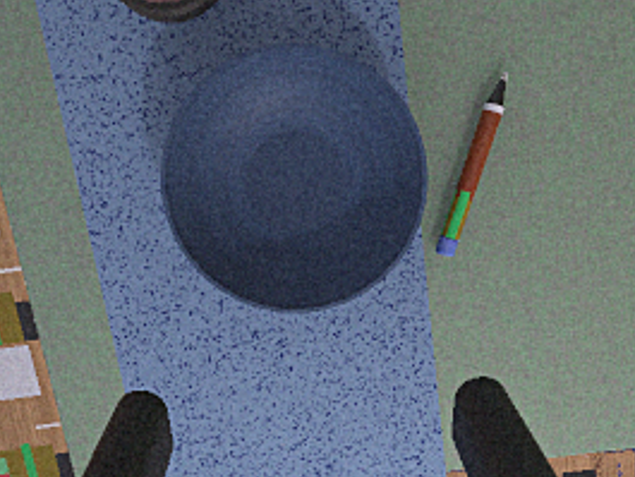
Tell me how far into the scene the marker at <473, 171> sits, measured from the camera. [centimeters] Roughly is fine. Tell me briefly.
Roughly 37 centimeters.
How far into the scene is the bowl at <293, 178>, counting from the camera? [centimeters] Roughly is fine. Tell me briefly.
Roughly 38 centimeters.
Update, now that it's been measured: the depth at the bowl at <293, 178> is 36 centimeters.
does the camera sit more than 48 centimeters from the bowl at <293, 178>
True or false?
False.
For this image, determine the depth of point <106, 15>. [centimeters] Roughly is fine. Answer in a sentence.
That's 35 centimeters.
